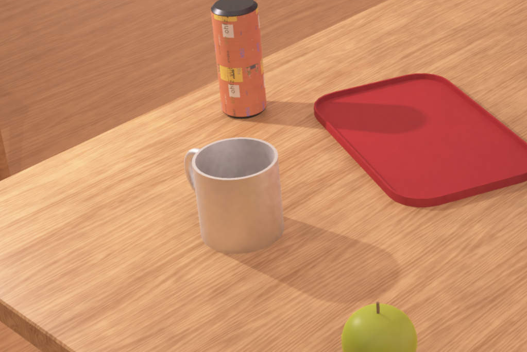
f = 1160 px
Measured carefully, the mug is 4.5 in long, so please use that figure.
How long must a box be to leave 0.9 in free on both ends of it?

That would be 6.3 in.

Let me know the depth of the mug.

It's 42 in away.

